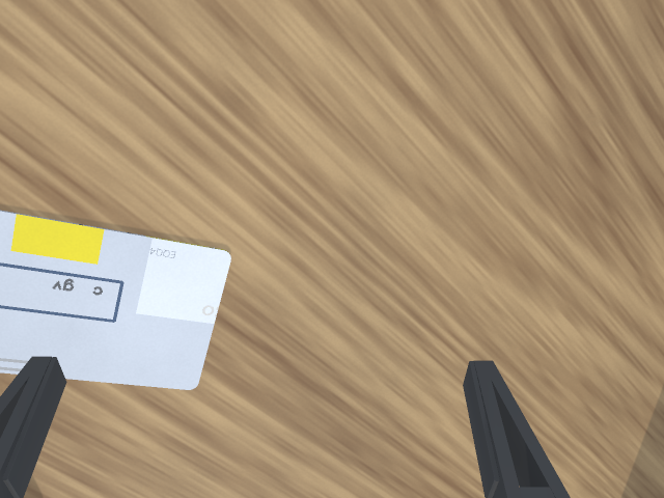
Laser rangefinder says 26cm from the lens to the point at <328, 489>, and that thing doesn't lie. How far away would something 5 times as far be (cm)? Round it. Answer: Going by the figure you gave, it's 130cm.
